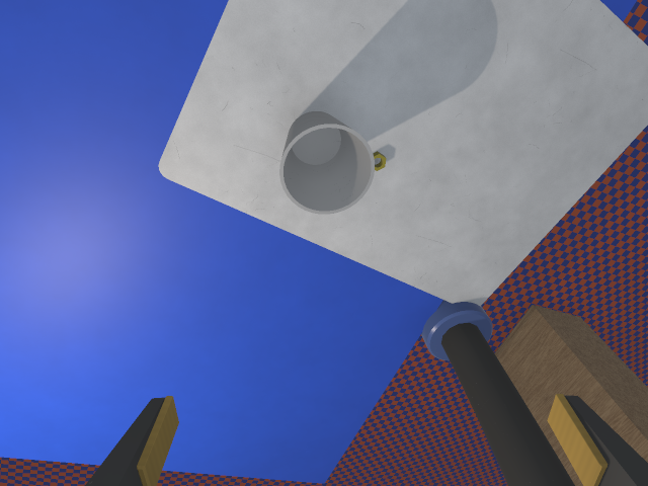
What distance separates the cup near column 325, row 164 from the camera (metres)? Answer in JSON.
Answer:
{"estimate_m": 0.426}
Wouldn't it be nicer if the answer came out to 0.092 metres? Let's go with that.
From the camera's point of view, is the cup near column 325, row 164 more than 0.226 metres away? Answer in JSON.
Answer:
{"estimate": true}
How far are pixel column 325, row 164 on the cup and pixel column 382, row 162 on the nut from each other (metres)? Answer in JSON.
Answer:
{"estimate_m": 0.058}
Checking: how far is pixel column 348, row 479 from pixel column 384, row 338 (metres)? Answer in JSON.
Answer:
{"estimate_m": 1.683}
